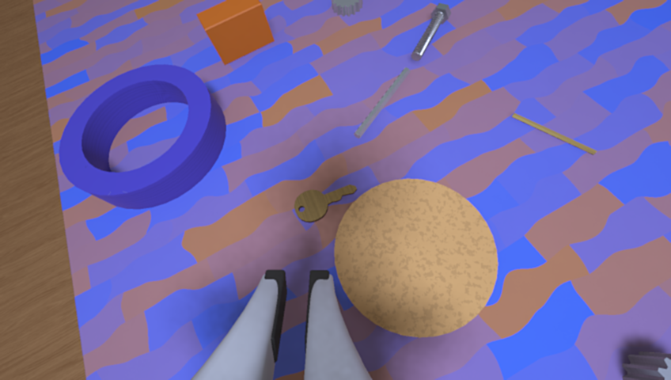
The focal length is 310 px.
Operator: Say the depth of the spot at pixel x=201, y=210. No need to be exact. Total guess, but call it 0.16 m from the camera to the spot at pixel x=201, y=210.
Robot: 0.21 m
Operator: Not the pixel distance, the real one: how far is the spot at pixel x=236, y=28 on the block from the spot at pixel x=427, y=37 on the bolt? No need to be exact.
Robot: 0.15 m
